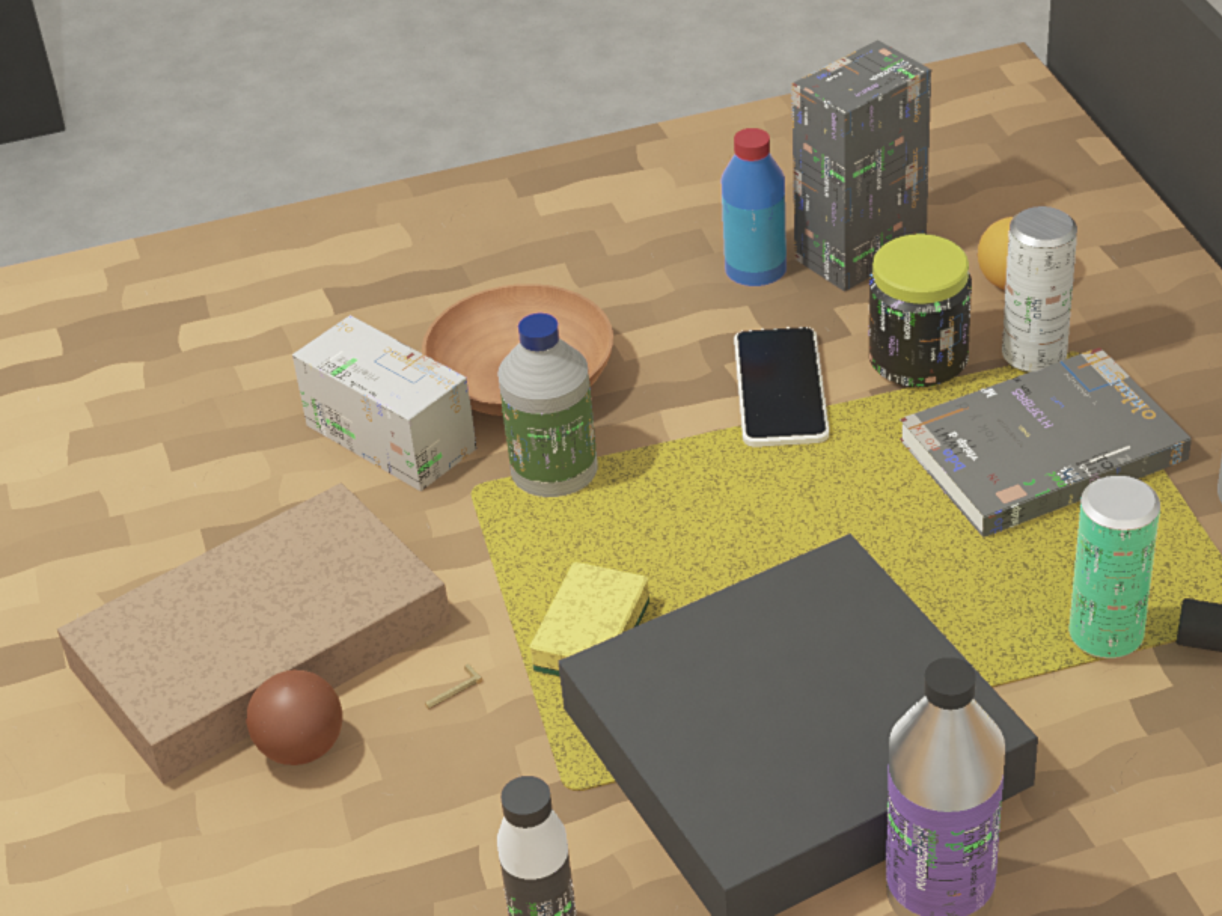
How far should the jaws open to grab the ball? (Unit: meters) 0.06 m
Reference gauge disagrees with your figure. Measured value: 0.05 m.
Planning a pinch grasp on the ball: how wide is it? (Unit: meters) 0.05 m
